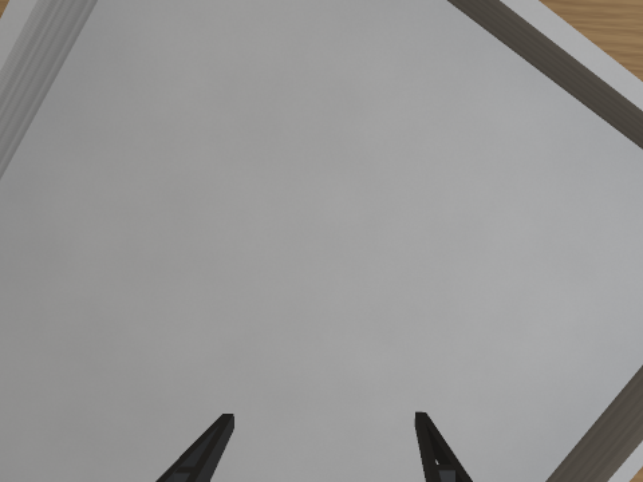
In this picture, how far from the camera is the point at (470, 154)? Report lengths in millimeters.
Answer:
144
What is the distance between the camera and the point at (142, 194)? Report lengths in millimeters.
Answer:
157
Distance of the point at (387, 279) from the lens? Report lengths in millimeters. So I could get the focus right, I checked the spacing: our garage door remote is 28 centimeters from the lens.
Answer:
154
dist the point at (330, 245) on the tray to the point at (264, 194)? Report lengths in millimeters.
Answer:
30
